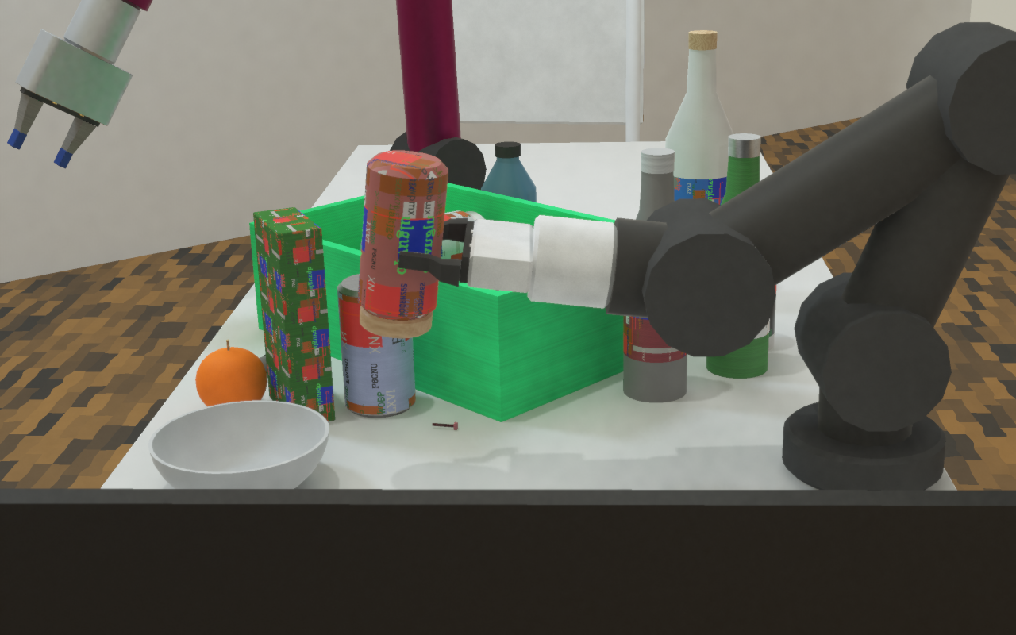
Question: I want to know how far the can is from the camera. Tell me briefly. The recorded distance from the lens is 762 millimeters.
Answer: The camera is separated from the can by 762 millimeters.

